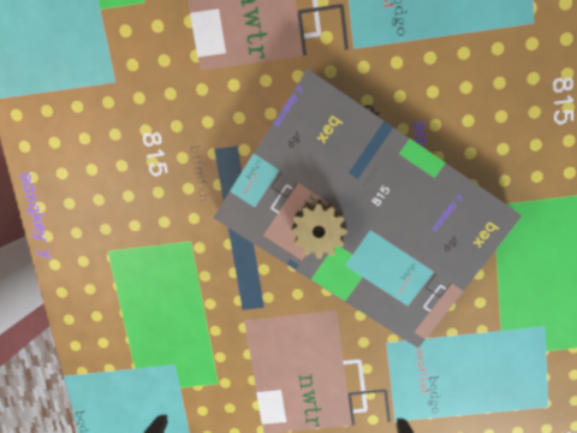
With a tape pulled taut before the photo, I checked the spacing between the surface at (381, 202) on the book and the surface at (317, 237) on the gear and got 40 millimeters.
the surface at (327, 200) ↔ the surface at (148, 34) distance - 133 millimeters
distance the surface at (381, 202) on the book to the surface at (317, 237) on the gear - 40 millimeters
